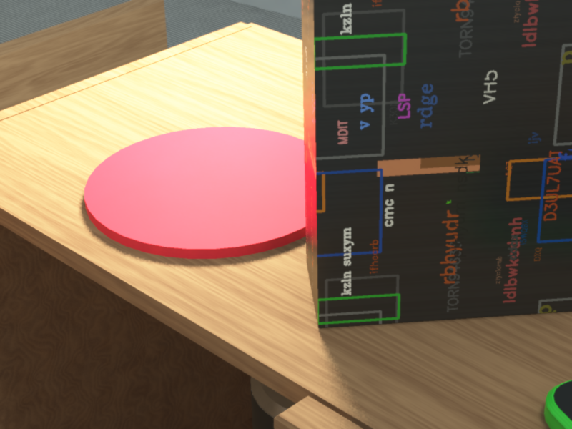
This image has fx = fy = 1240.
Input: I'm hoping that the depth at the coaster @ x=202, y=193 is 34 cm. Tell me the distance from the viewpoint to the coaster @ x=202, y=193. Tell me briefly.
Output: It's 45.8 cm away.
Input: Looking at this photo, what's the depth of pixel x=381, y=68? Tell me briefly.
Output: About 34.5 cm.
